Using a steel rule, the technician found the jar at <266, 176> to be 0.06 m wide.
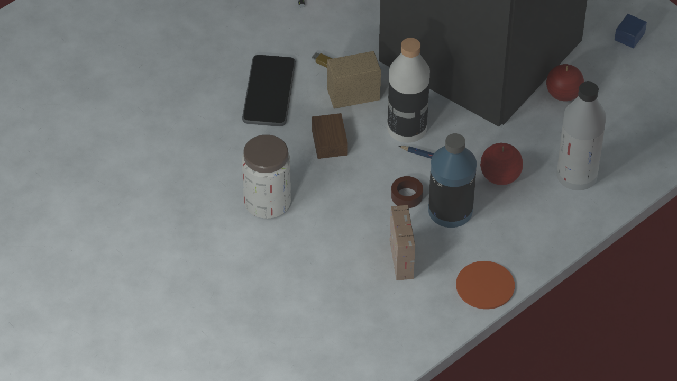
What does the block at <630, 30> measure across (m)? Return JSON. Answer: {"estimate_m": 0.04}
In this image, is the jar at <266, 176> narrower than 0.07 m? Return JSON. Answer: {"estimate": true}
